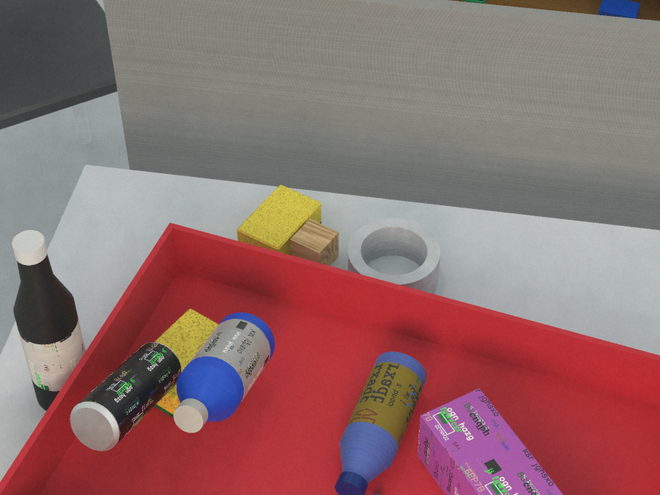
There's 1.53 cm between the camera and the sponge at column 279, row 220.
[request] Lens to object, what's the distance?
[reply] About 1.53 m, going by the photo. Is 1.53 cm a typo?
